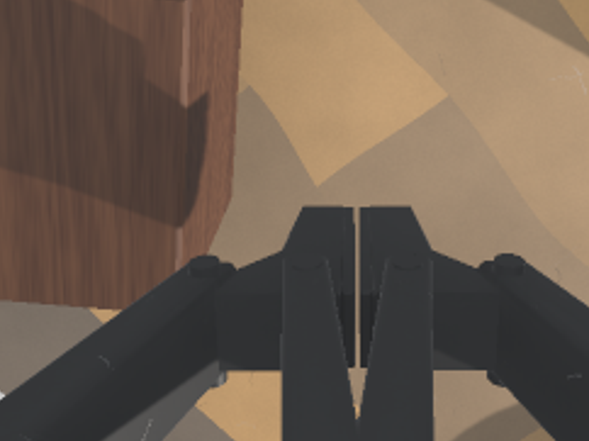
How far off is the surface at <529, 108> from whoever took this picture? 0.173 meters
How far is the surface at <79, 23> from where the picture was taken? 0.111 meters
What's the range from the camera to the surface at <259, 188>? 0.189 meters
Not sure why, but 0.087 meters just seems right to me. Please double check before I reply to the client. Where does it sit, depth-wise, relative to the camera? 0.189 meters
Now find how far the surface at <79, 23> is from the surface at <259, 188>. 0.085 meters
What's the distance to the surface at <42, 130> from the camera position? 0.12 meters
